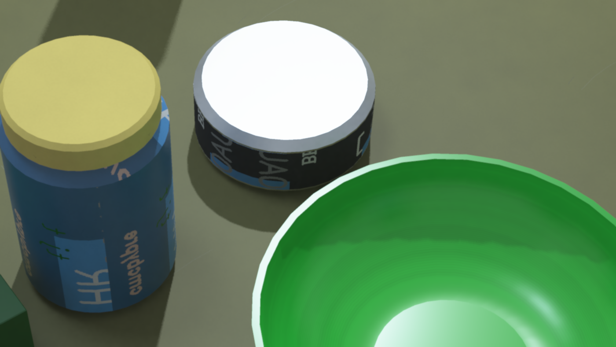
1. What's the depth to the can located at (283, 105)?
24.4 inches
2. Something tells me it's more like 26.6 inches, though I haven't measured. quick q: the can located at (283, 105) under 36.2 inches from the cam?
Yes
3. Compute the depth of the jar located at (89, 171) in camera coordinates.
20.3 inches
